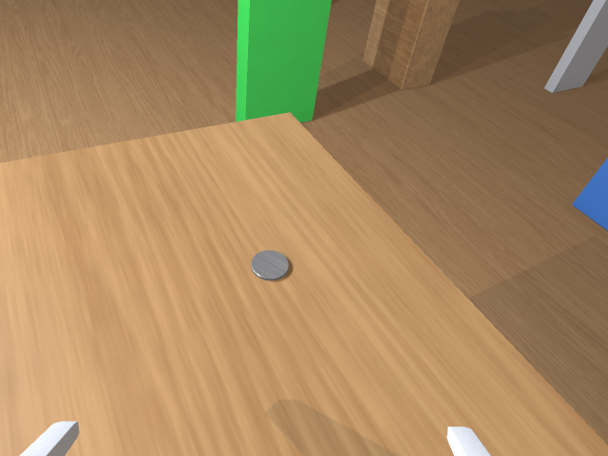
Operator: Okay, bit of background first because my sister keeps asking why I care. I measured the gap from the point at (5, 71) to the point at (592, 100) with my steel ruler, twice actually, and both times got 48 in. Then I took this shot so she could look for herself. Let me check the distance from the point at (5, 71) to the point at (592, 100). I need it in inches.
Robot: 48 in
